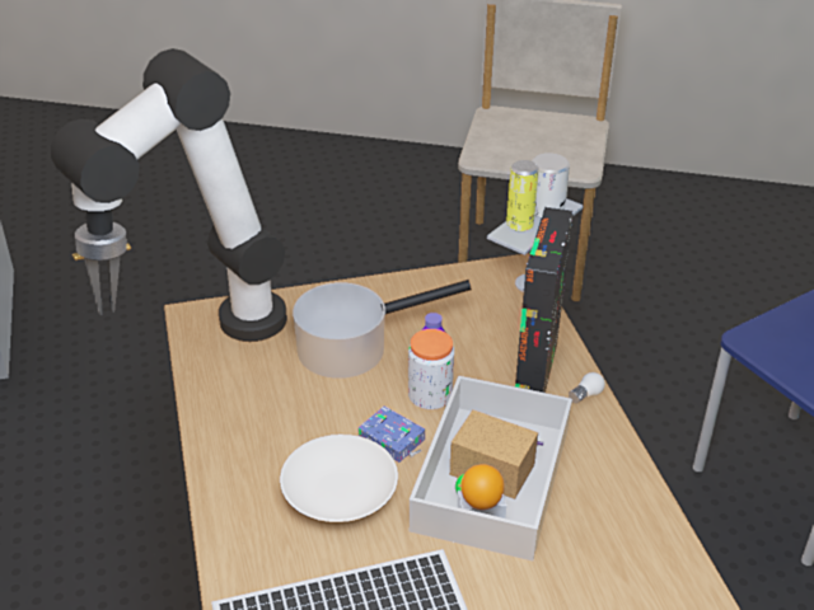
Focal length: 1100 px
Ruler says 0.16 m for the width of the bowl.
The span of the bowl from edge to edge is 0.16 m.
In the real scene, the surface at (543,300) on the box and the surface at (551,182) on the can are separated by 0.32 m, point to point.
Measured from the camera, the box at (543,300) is 1.56 m away.
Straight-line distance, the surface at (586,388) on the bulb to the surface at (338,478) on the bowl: 0.41 m.
